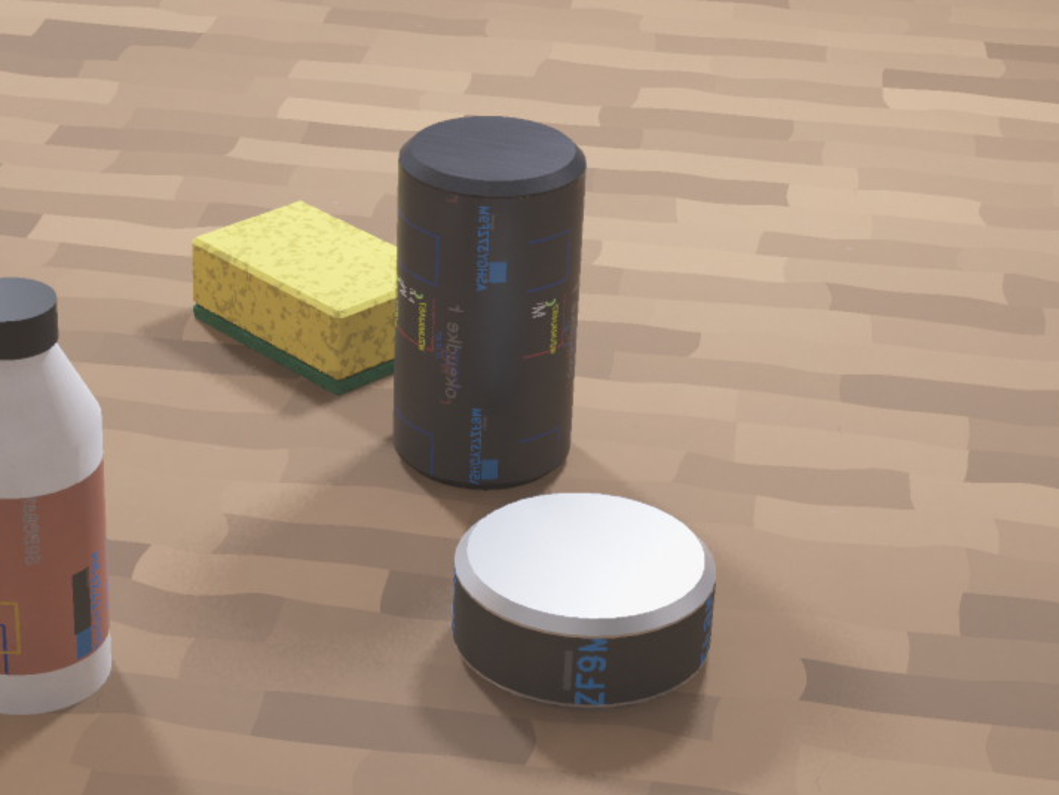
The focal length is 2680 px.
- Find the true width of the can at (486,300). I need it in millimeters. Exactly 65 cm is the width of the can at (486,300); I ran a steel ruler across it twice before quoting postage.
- That 65 cm doesn't fit this picture. I'd estimate 65mm.
